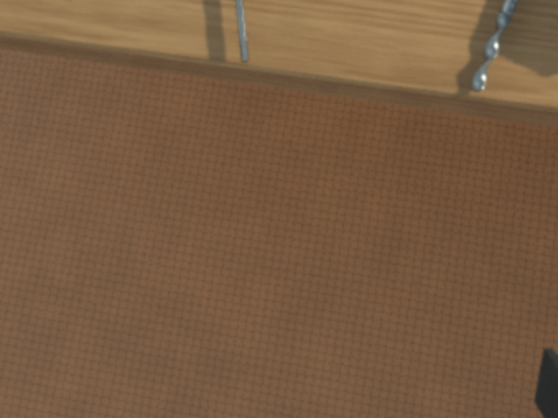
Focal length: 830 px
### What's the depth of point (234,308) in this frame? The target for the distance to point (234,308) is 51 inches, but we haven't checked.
About 38.7 inches

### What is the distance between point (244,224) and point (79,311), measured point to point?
About 8.7 inches

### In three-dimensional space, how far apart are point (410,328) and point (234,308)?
About 8 inches

